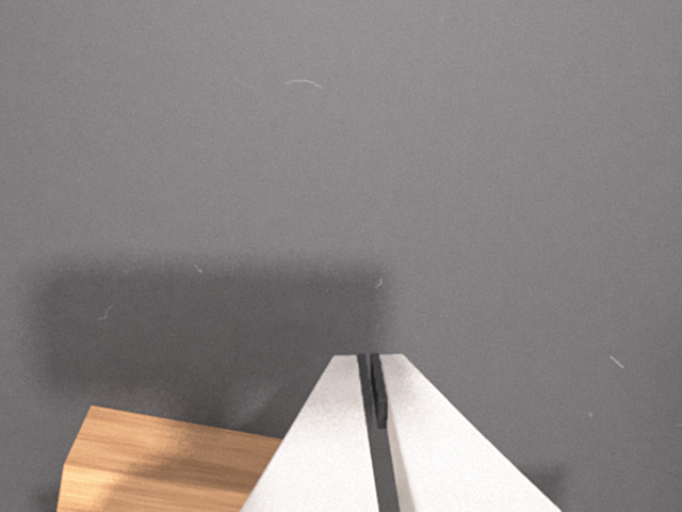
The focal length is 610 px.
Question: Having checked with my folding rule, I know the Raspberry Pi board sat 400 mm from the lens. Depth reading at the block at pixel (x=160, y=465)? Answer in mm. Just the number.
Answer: 148

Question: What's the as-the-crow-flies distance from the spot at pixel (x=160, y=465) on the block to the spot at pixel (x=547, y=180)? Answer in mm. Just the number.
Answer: 116

